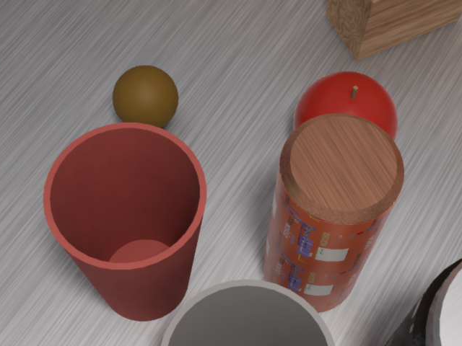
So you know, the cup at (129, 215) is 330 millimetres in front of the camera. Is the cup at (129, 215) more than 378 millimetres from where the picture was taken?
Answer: nope
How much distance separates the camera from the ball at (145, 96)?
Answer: approx. 353 millimetres
